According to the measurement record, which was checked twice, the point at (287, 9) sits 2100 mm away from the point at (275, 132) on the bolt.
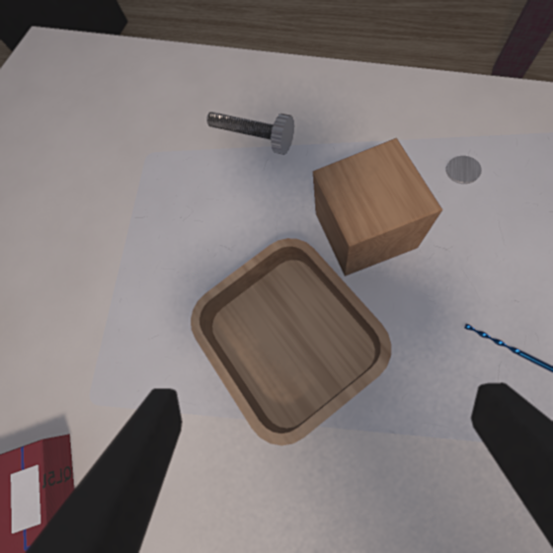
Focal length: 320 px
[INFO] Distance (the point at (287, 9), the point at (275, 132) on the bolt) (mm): 2100
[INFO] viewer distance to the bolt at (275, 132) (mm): 284
